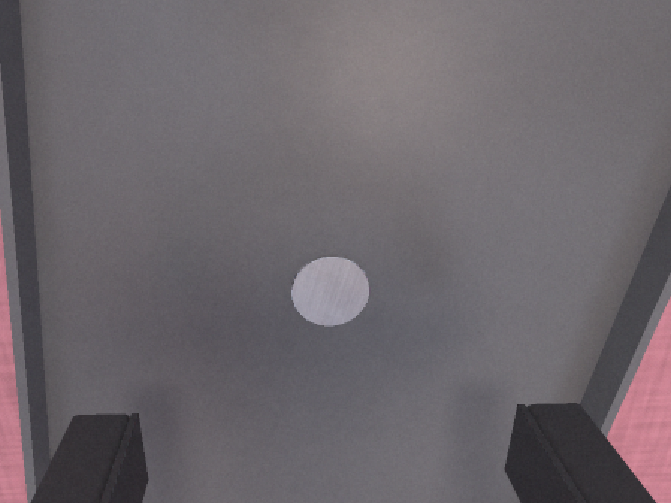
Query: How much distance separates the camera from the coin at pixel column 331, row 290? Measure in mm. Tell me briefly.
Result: Depth: 156 millimetres.
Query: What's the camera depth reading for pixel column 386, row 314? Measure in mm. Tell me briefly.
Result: Looks like 163 millimetres.
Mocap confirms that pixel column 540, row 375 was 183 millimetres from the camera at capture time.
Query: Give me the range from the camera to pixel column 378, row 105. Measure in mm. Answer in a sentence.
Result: That's 144 millimetres.
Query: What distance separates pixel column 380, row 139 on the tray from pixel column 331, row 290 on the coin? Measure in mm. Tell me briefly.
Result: Straight line: 44 millimetres.
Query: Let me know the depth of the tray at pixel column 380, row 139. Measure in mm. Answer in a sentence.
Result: The depth is 148 millimetres.
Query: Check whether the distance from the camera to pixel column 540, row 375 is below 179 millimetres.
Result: No.
